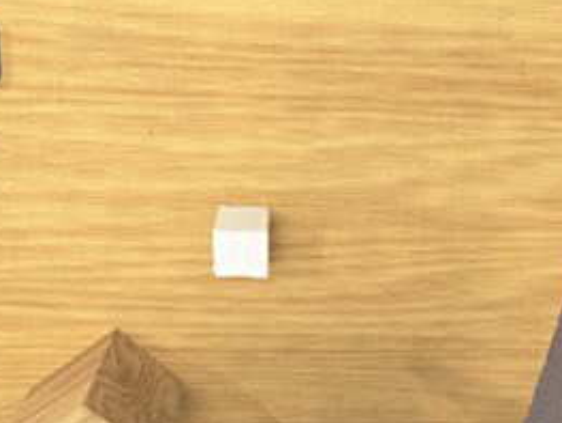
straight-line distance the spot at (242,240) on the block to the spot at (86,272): 7.6 centimetres
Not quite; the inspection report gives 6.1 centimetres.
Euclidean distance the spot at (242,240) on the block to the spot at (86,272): 6.1 centimetres
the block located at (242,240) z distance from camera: 15 centimetres
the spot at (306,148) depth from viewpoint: 15.3 centimetres
